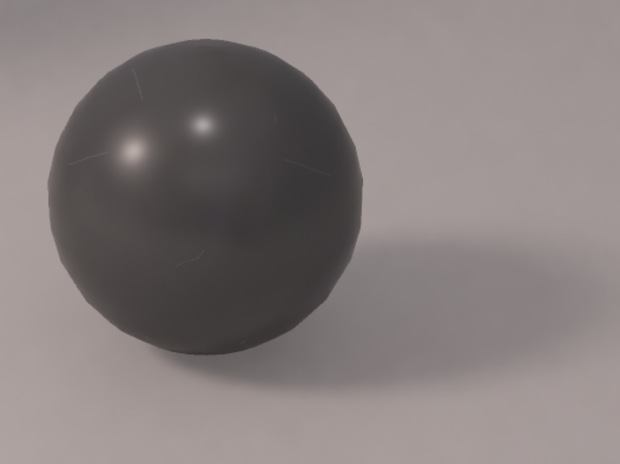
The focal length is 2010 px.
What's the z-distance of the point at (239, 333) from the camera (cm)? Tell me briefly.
Its depth is about 41 centimeters.
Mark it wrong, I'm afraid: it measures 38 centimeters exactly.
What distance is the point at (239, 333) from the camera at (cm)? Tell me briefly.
38 centimeters from the camera.
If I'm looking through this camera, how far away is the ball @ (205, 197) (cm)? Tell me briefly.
36.4 centimeters.
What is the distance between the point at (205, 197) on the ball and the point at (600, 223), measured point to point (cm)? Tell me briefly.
13 centimeters
